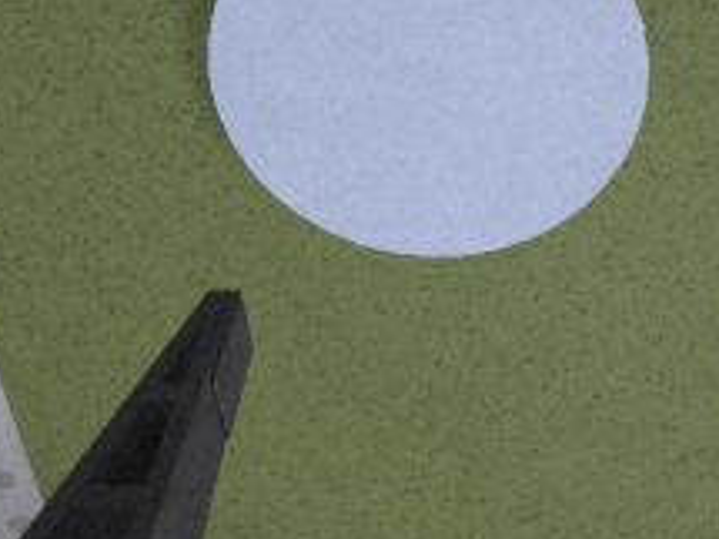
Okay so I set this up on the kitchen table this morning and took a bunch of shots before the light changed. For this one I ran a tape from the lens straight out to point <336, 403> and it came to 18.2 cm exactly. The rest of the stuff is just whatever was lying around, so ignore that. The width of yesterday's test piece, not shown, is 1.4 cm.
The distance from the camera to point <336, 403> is 18.2 cm.
